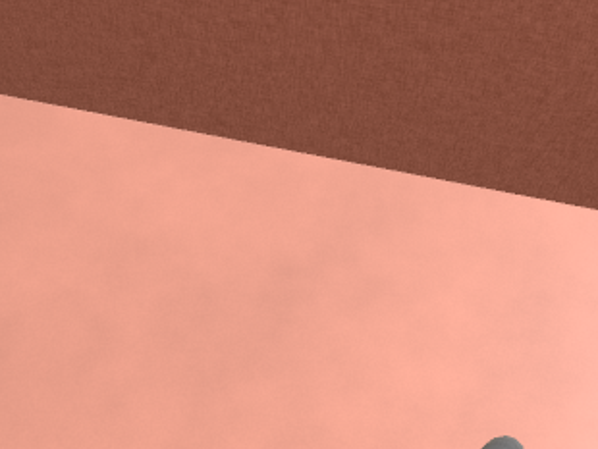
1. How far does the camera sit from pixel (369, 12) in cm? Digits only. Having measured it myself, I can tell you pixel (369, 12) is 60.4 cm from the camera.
60.4
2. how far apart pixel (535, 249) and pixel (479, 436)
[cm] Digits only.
6.1
